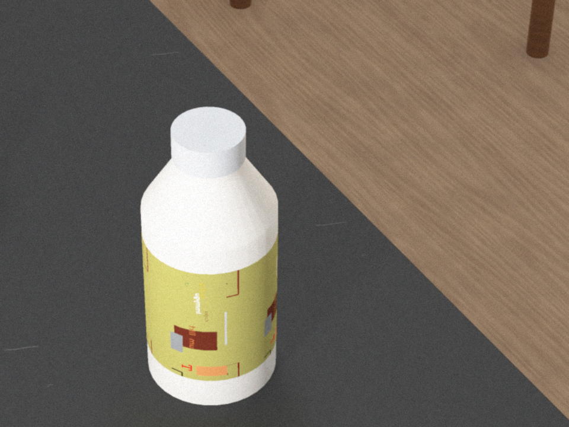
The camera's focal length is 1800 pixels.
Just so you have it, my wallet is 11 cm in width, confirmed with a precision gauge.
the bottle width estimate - 6 cm
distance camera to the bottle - 73 cm
